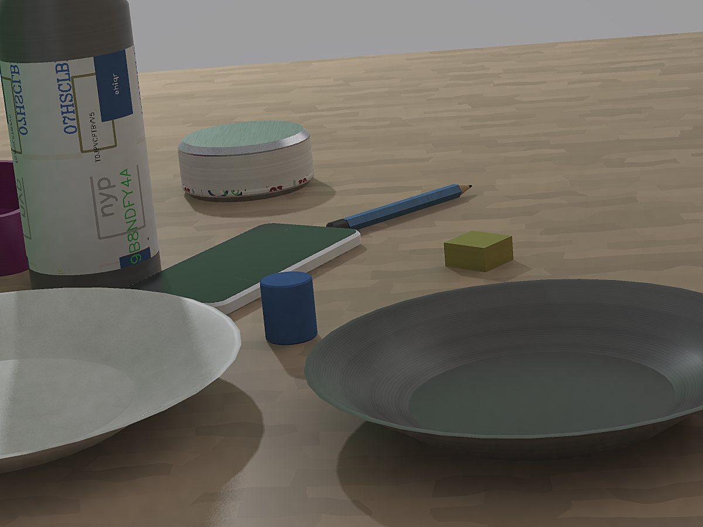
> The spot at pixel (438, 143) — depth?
1179mm
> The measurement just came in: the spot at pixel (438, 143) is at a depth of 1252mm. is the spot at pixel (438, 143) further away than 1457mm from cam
no
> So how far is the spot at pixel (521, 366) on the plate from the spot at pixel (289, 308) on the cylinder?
127mm
